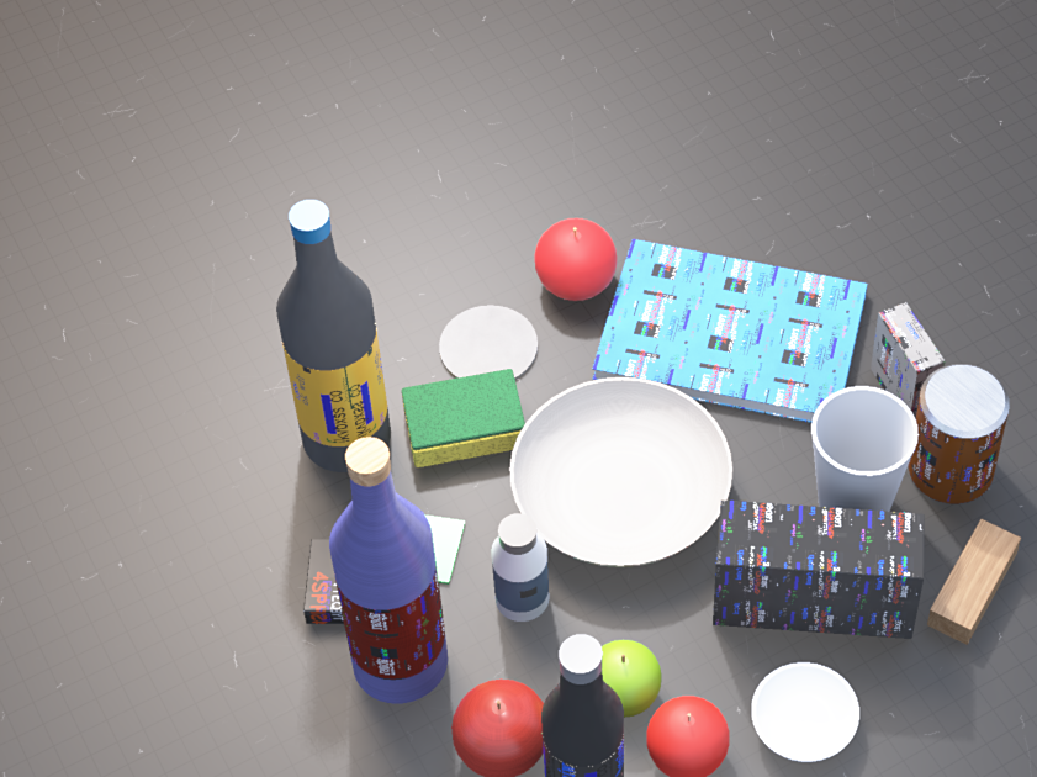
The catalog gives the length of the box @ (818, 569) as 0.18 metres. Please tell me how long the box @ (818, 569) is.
It's 0.18 metres long.
